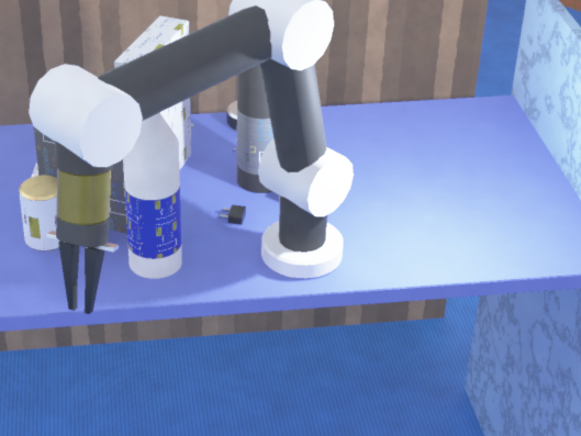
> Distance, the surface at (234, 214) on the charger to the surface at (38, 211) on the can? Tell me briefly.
1.1 feet or so.
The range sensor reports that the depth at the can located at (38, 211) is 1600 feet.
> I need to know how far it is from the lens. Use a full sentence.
About 6.4 feet, going by the photo. Is 1600 feet a typo?
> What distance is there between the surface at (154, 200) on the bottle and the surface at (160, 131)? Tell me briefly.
Straight line: 0.4 feet.
